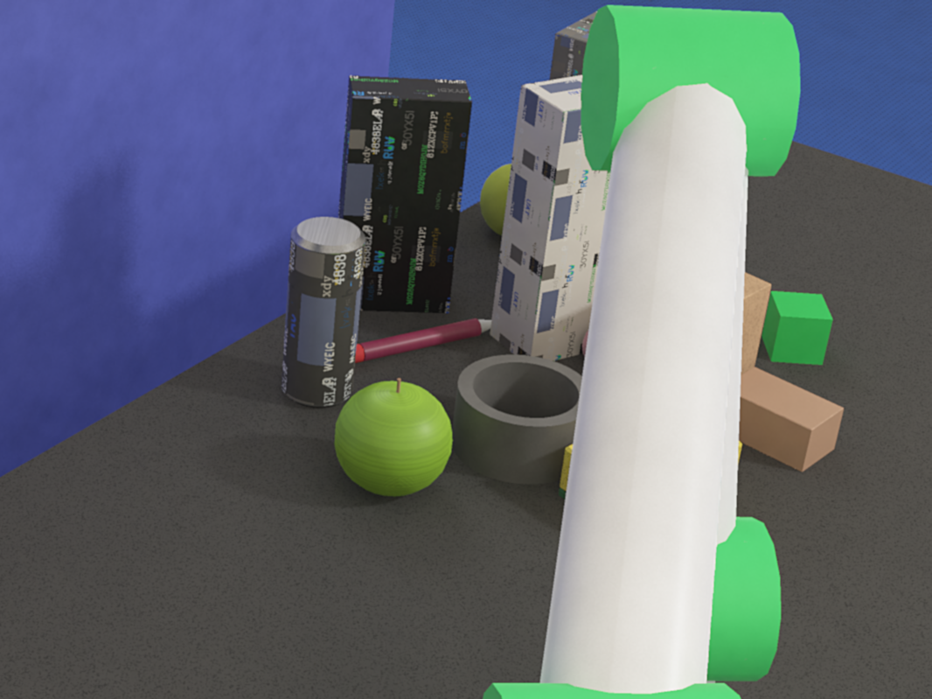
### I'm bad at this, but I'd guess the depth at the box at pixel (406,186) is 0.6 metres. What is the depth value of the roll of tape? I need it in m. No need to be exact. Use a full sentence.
The camera sees the roll of tape at a depth of 1.3 metres.

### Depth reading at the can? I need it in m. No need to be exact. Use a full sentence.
The camera is separated from the can by 1.3 metres.

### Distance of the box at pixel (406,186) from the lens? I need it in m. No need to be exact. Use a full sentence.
The scene depth at the box at pixel (406,186) is 1.5 metres.

